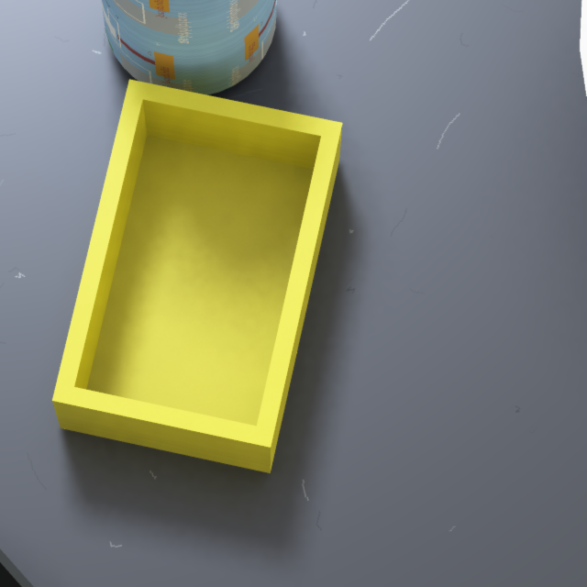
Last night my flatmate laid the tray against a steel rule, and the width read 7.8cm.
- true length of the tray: 12.5cm.
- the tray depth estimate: 112.1cm.
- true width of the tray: 7.8cm.
